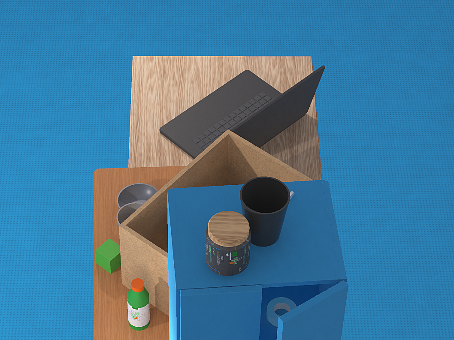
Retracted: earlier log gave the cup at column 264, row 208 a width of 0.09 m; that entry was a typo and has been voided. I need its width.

~0.08 m

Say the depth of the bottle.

~3.3 m

